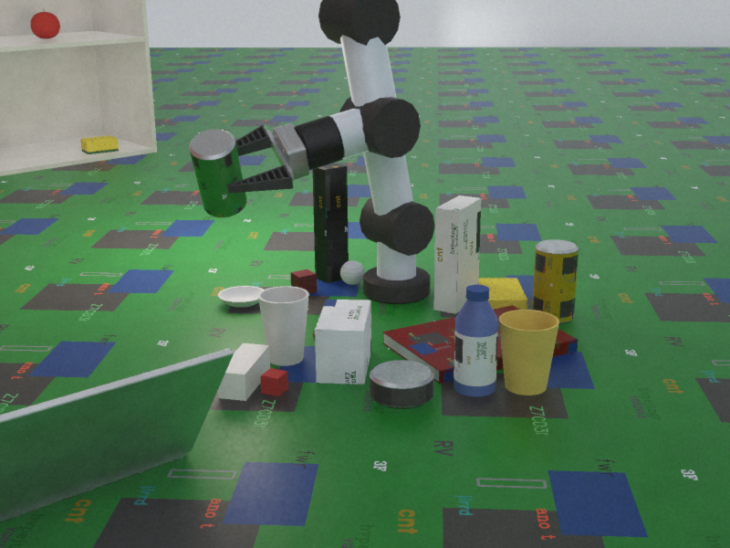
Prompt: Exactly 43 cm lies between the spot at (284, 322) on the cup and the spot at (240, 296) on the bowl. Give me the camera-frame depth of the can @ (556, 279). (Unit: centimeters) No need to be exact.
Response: 208 cm from the camera.

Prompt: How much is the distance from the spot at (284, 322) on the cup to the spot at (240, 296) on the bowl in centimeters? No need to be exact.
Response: I'll go with the given 43 cm.

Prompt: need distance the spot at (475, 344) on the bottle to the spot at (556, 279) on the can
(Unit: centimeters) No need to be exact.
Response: It comes to 41 cm.

